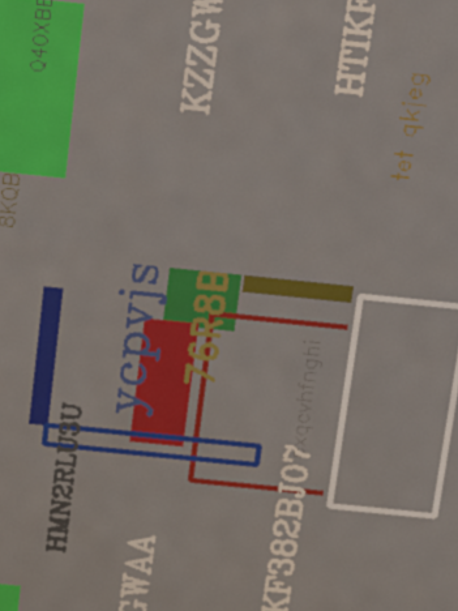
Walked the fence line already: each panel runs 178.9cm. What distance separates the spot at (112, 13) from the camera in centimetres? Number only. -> 79.1
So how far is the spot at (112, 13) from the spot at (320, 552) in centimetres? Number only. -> 13.4
